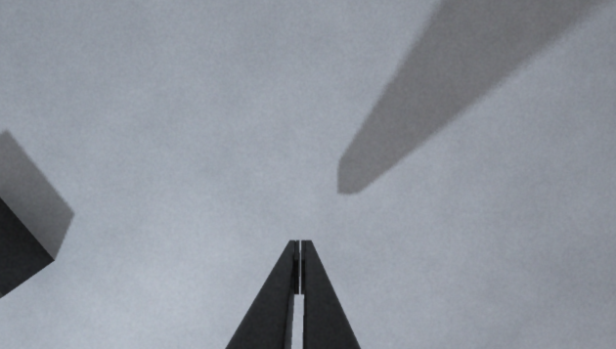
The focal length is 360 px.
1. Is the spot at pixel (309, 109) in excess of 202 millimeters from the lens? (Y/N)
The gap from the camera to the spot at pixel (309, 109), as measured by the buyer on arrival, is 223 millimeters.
Y
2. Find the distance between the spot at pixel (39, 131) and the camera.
225 millimeters.
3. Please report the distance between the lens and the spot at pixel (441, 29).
That's 213 millimeters.
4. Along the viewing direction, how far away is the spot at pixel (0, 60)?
That's 215 millimeters.
